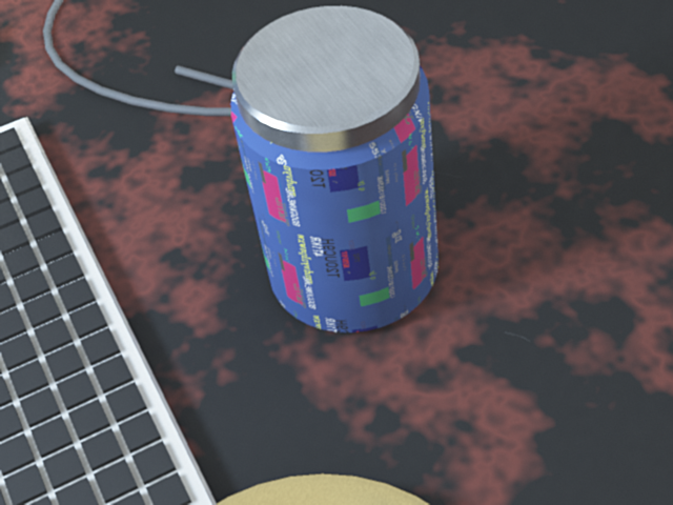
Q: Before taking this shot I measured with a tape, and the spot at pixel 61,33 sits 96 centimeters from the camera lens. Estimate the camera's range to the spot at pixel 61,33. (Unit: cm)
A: That's 96 centimeters.
